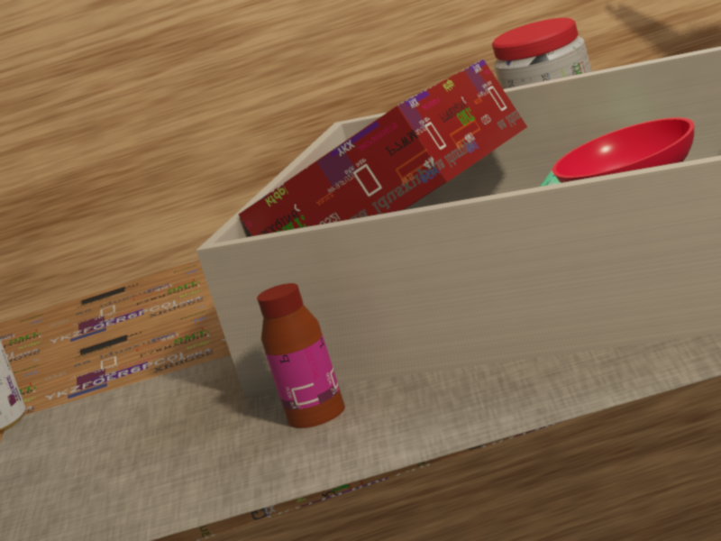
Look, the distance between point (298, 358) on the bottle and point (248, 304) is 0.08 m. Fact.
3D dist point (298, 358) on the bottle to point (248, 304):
0.08 m
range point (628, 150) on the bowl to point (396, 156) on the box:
0.15 m
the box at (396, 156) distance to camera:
1.14 m
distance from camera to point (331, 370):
1.1 m
